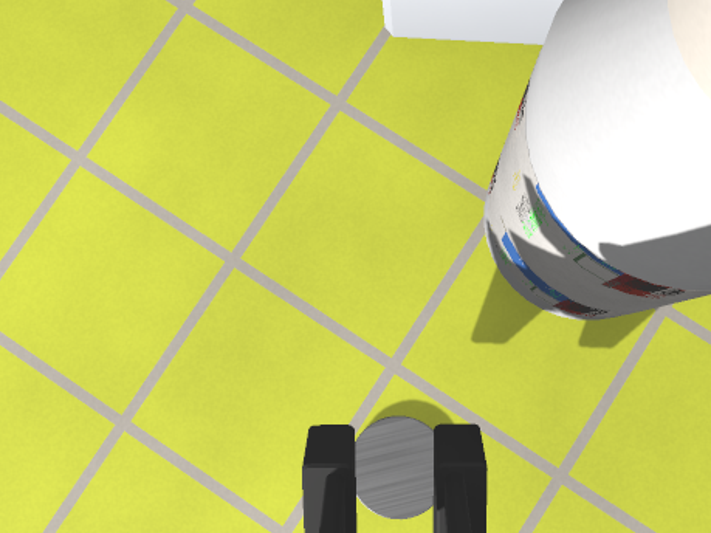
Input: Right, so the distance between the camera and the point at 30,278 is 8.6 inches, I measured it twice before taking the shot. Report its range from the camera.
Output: 8.6 inches
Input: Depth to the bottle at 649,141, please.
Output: 3.8 inches
